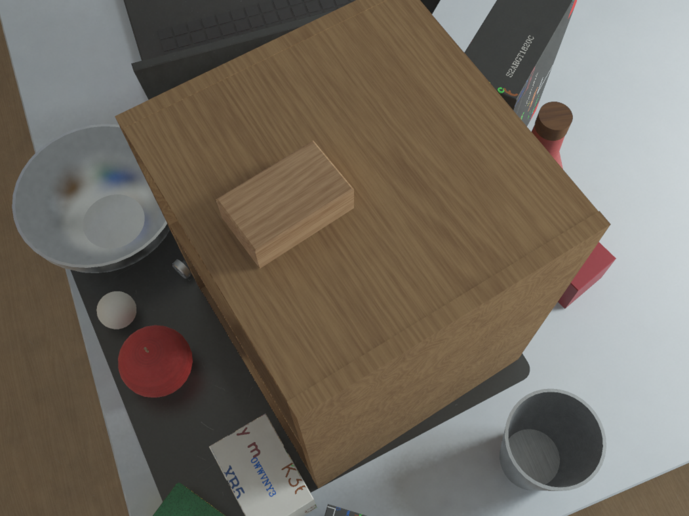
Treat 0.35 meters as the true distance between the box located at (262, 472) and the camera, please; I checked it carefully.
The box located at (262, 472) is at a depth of 0.35 meters.
